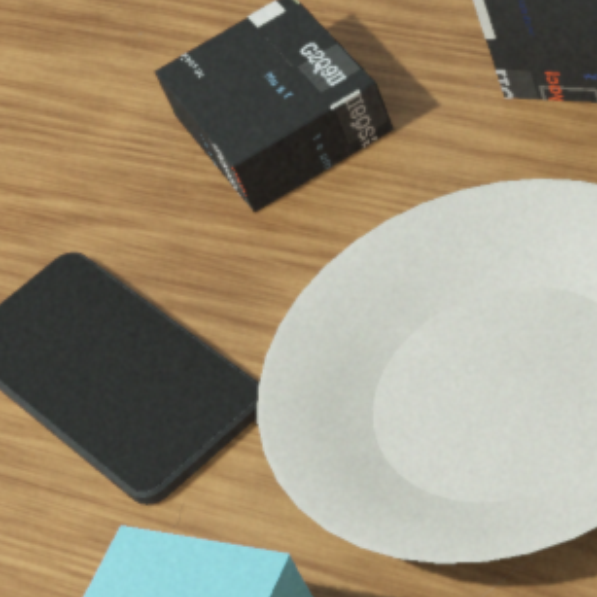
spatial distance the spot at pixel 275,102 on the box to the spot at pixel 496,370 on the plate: 17.8 cm
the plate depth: 87.4 cm
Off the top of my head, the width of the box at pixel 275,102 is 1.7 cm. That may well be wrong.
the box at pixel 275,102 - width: 7.7 cm
